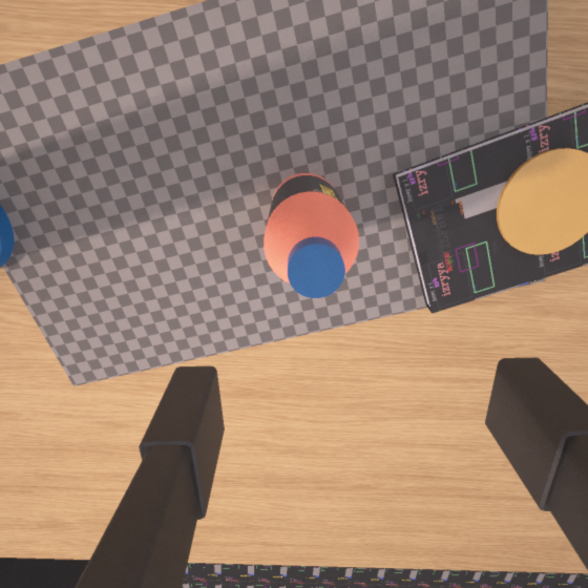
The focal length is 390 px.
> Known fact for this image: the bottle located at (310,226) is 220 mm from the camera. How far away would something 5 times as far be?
1100 mm
